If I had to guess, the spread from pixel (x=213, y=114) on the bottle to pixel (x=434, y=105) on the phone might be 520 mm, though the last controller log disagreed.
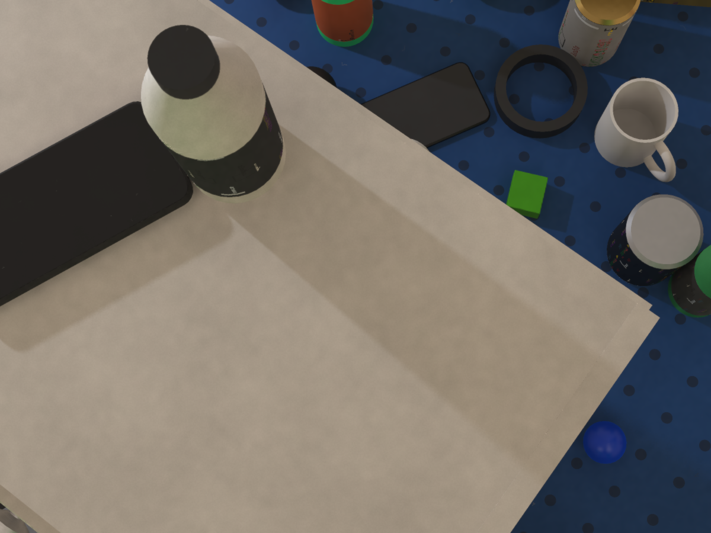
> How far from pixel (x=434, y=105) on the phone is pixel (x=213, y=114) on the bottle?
The distance from pixel (x=213, y=114) on the bottle to pixel (x=434, y=105) on the phone is 703 mm.
